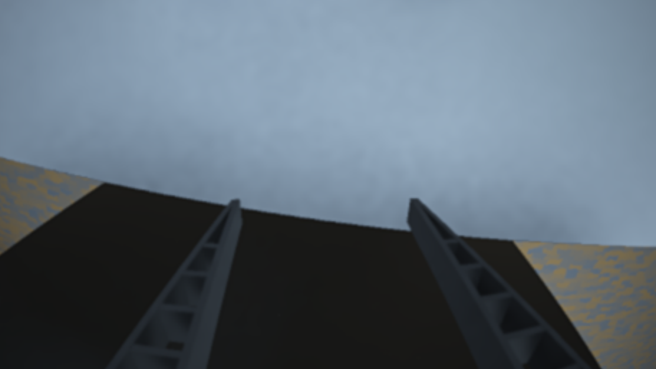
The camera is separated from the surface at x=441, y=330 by 52.6 centimeters.
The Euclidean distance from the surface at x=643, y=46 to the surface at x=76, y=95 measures 61.8 centimeters.
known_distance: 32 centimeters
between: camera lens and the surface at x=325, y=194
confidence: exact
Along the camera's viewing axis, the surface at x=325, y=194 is 32 centimeters out.
